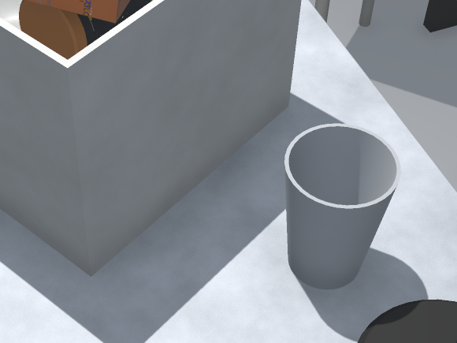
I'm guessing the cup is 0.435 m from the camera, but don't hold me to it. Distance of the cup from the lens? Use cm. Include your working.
True size: about 7.2 cm
Endpoints: (286, 206), (387, 206)
Size in the image = 387 - 286 = 101 px
Focal length: about 970 px
Depth = focal length * true size / size in the image = 970 * 7.2 / 101 = 69.1 cm
